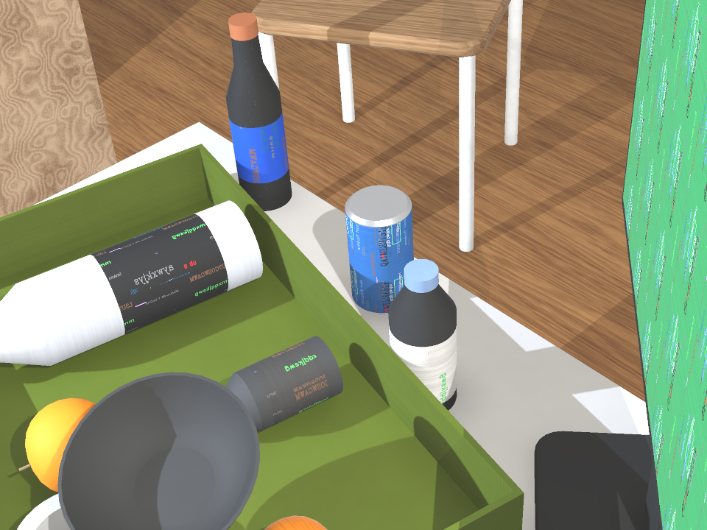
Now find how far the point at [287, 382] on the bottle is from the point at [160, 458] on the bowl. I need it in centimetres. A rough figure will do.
14 centimeters.

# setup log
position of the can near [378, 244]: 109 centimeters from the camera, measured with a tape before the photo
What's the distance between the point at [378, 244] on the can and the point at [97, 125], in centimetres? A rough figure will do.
77 centimeters.

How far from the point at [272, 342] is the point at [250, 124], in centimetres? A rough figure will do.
25 centimeters.

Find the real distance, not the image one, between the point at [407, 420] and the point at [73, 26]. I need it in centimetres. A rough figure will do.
88 centimeters.

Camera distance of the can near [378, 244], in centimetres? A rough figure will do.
109 centimeters.

